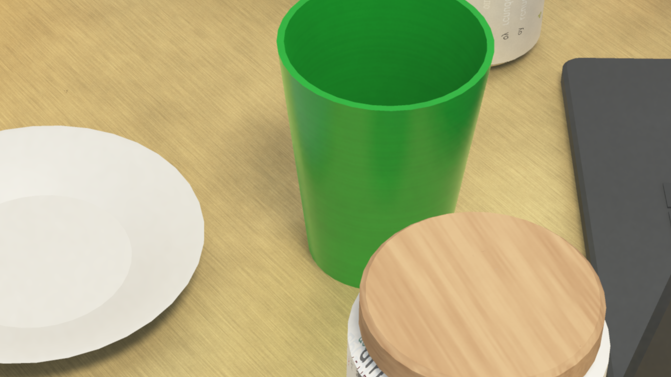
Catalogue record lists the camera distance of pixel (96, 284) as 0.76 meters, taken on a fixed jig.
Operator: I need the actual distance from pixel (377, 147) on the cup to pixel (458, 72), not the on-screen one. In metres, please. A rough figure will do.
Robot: 0.07
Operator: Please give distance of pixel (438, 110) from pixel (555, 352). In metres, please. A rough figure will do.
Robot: 0.16
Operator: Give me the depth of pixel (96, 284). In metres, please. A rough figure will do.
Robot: 0.76
